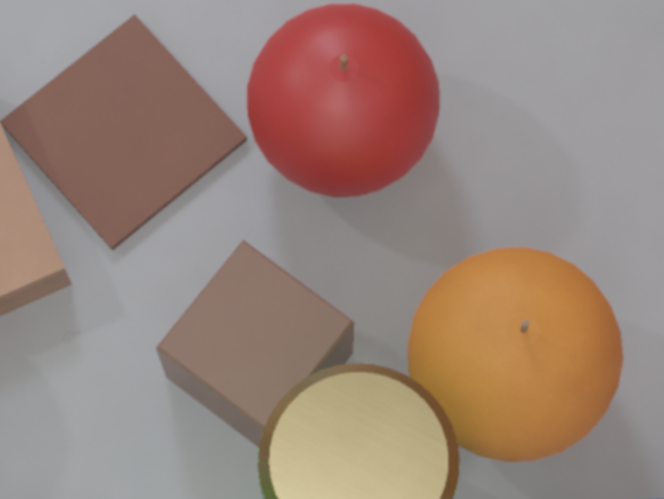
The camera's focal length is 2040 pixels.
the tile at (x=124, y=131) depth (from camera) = 815mm.
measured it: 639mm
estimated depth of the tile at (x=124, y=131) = 639mm.
